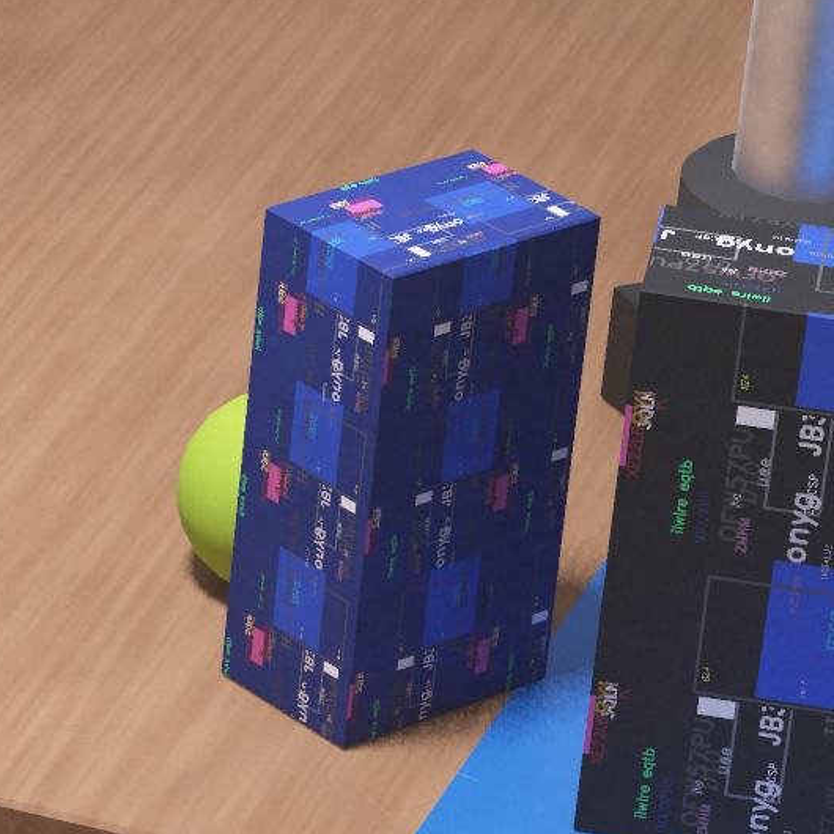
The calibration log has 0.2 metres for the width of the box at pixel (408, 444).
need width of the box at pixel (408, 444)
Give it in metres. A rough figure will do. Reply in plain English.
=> Width-wise, the box at pixel (408, 444) comes in at 0.2 metres.
